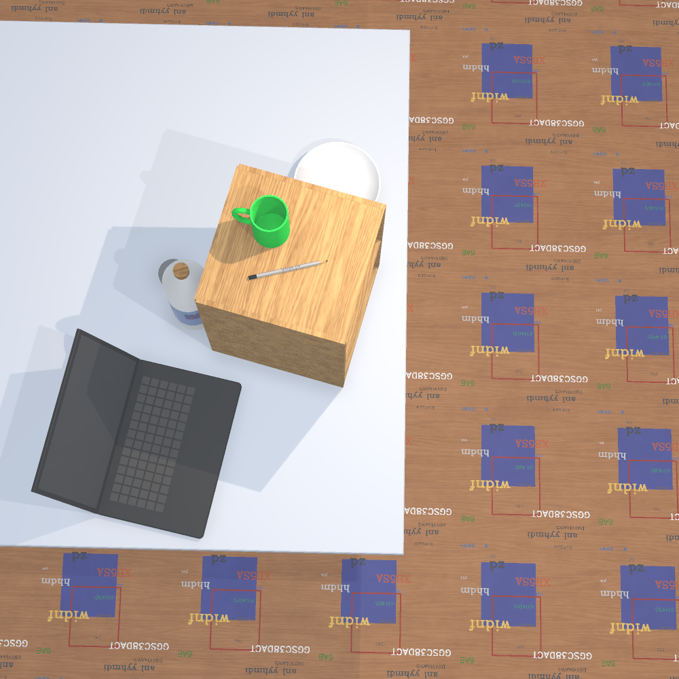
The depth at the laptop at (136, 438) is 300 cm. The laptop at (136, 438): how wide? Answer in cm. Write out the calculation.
Distance ~ 300.0 cm (your figure)
Opposite edges: (54, 411), (223, 459)
Size in pixels = sqrt((223 - 54)**2 + (459 - 411)**2) = 176 px
Focal length ~ 1520 px
Physical size = distance * size in pixels / focal length = 300.0 * 176 / 1520 = 34.7 cm
